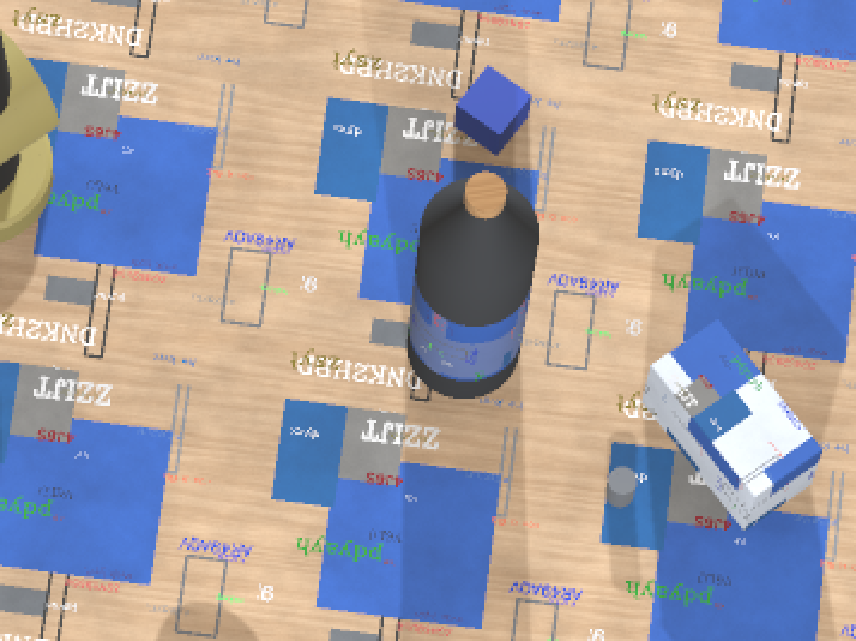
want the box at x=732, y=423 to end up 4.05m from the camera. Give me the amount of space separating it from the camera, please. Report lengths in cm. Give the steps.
Physical span: about 8.5 cm
Edges: (689, 458), (773, 390)
Span in pixels = sqrt((773 - 689)^2 + (458 - 390)^2) = 108 px
Focal length: about 5260 px
Distance from the camera = focal length * physical span / span in pixels = 5260 * 8.5 / 108 = 414.0 cm
